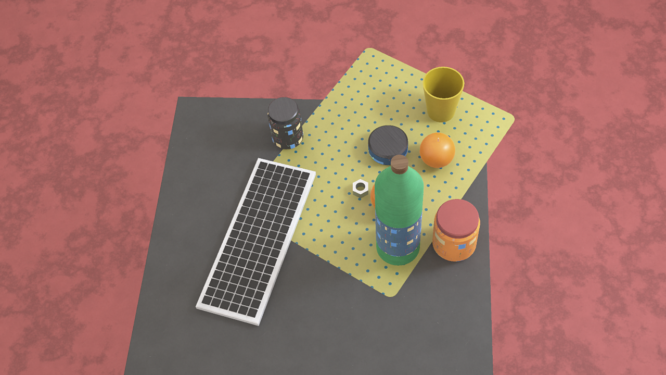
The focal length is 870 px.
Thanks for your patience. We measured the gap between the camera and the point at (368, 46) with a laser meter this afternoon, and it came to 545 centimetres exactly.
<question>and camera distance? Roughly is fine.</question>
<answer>Relative to the camera, the point at (368, 46) sits at a depth of 545 centimetres.</answer>
